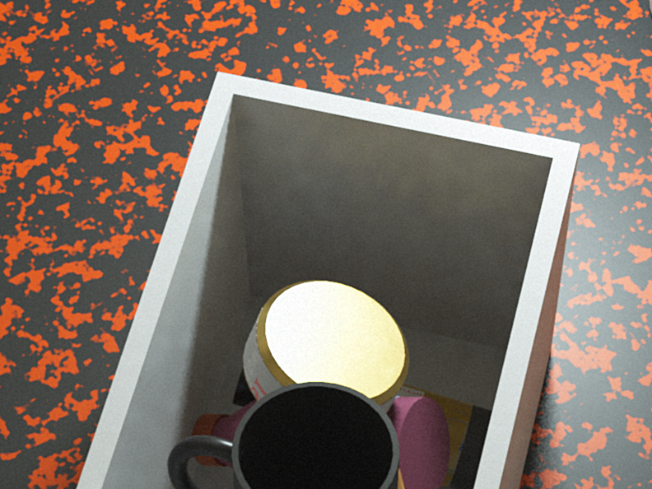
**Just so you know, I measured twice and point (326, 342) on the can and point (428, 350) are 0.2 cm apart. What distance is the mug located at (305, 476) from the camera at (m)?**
1.21 meters

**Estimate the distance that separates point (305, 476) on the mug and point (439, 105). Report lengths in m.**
0.39 meters

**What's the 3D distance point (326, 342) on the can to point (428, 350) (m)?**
That 0.2 cm doesn't fit this picture. I'd estimate 0.2 meters.

